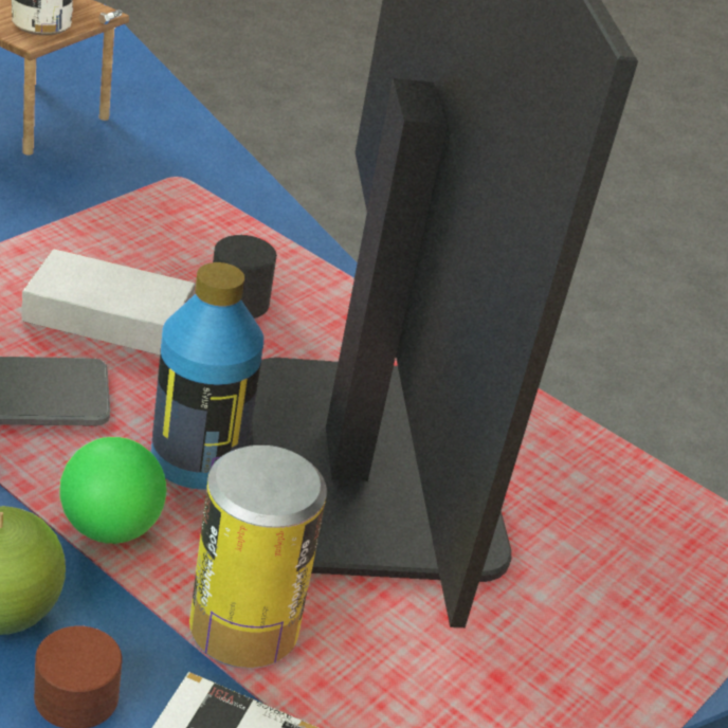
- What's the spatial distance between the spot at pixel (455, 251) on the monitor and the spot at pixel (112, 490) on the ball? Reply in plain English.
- It's about 25.4 cm.
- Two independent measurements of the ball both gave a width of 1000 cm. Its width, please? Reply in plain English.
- 1000 cm can't be right. It looks like about 6.4 cm.
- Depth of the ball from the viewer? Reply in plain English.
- Around 83.5 cm.
